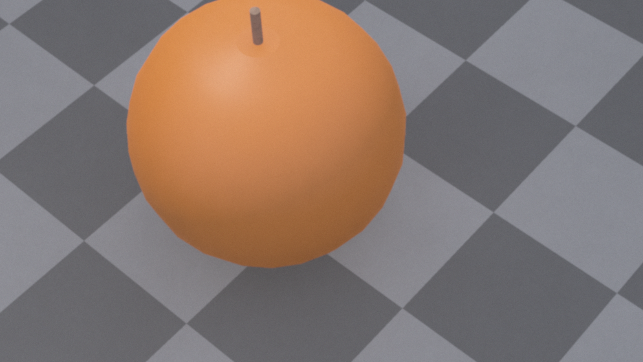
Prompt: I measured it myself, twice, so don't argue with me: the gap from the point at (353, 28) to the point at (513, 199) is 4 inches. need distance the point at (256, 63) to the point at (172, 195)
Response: 2 inches

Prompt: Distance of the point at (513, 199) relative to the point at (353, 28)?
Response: 4 inches

